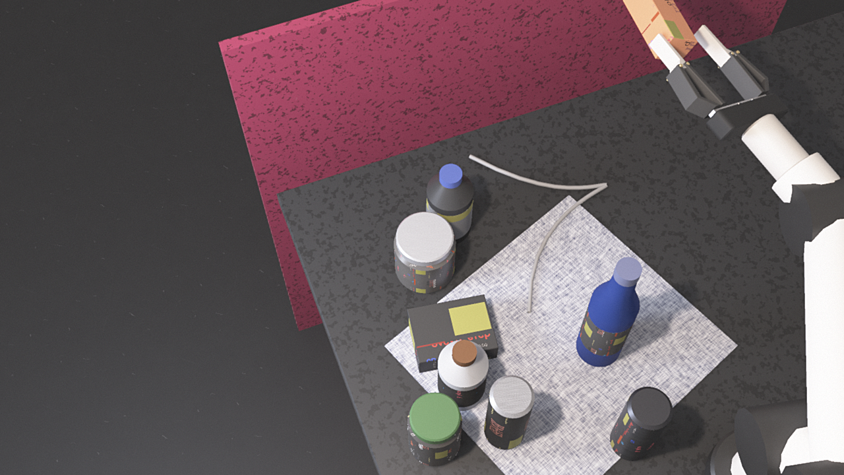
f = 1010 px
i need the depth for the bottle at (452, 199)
133.2 centimeters
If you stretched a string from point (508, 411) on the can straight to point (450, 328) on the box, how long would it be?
18.7 centimeters
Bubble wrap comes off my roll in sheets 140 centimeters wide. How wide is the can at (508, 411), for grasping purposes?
5 centimeters
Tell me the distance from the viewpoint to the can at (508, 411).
116.6 centimeters
